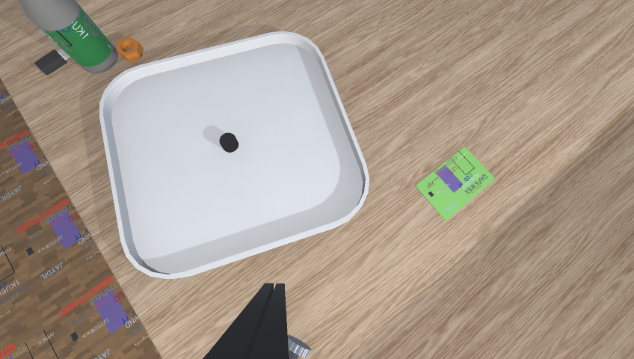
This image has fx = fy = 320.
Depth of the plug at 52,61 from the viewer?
16 in
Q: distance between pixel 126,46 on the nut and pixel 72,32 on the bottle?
2.9 in
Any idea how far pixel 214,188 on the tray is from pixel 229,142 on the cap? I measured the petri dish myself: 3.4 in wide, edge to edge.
2.2 in
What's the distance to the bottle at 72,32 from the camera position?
13.9 in
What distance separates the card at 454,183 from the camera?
15.4 in
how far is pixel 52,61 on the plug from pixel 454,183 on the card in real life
20.7 in
